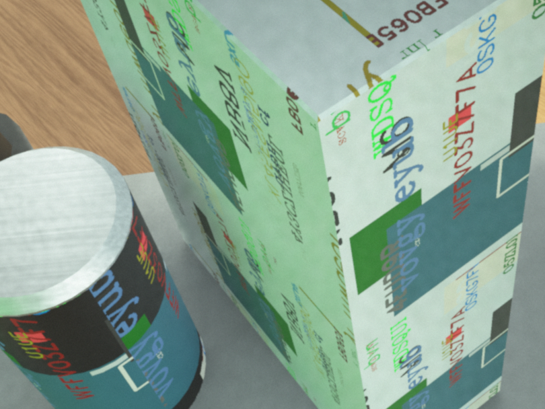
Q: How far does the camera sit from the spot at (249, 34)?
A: Somewhere near 18 centimeters.
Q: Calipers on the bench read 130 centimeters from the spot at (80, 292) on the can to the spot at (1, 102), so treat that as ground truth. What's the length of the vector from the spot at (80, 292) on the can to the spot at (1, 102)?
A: It's 130 centimeters.
